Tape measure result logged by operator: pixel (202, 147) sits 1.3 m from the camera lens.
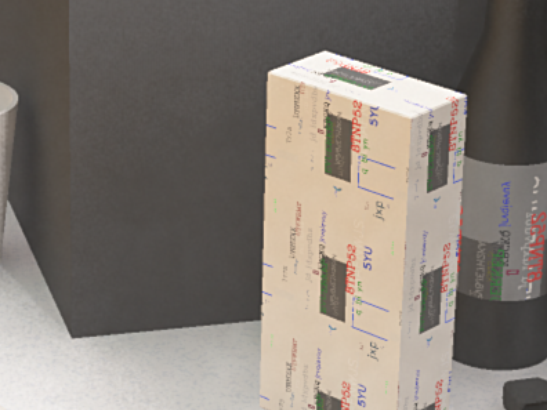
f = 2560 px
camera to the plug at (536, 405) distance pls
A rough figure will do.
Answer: 1.2 m.
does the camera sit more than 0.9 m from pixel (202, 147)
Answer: Yes.
